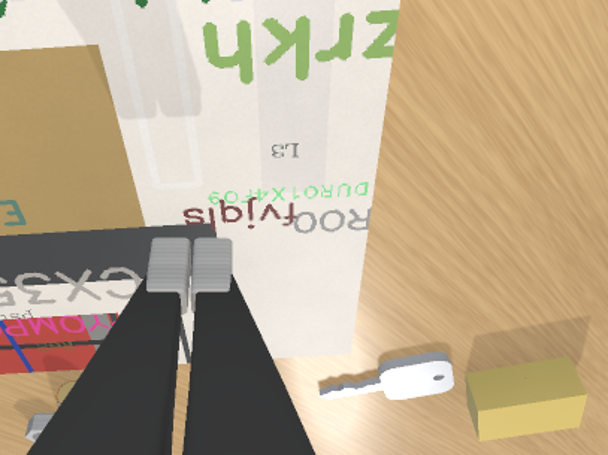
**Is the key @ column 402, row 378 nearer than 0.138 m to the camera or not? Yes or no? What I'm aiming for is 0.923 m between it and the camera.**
No

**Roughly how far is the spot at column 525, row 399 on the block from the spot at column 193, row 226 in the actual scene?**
Roughly 0.137 m

